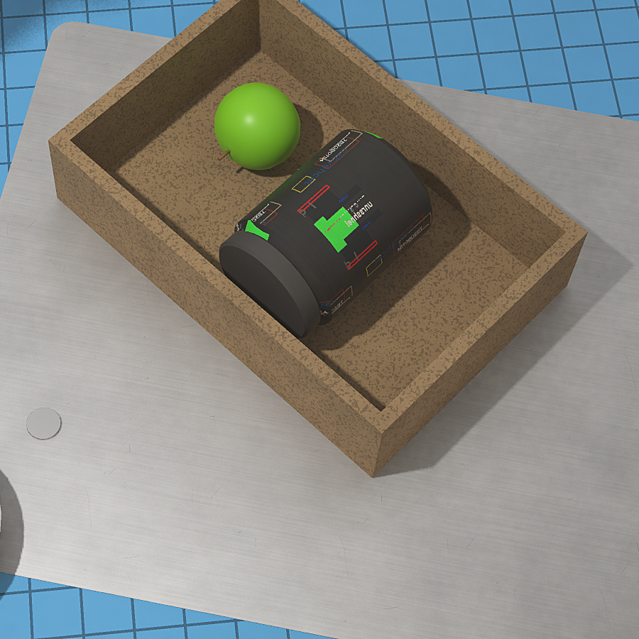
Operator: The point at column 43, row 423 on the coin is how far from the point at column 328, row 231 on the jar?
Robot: about 9 inches
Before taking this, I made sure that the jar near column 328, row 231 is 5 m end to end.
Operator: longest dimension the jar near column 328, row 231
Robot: About 5 inches, going by the photo. Is 5 m a typo?
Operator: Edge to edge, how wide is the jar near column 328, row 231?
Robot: about 3 inches
